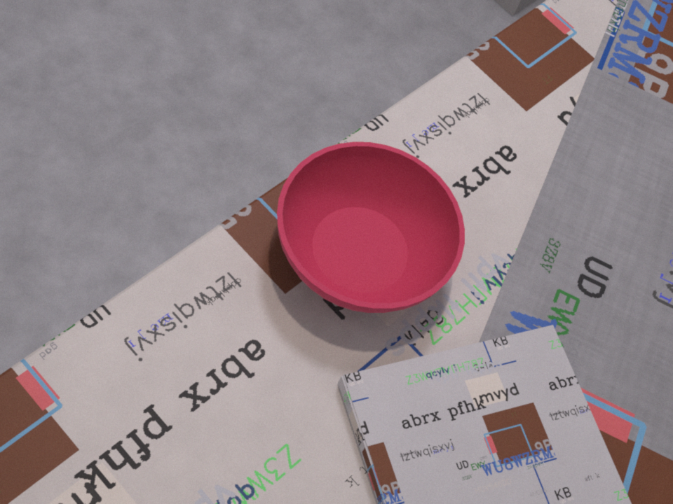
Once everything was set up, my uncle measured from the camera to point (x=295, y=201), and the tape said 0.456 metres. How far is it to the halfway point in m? 0.228 metres
